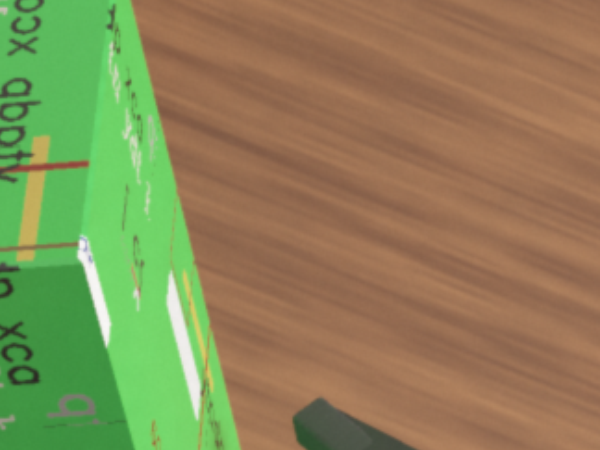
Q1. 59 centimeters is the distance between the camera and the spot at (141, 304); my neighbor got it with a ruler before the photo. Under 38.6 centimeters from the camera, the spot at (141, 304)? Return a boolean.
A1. false

